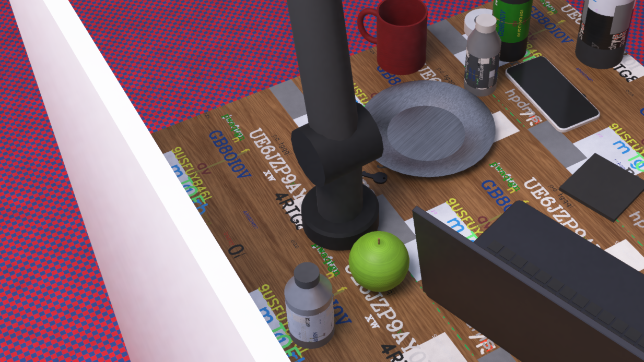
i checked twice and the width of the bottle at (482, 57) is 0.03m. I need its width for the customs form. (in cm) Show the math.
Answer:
Real size ~ 3.0 cm (your figure)
So the width is 3.0 cm.
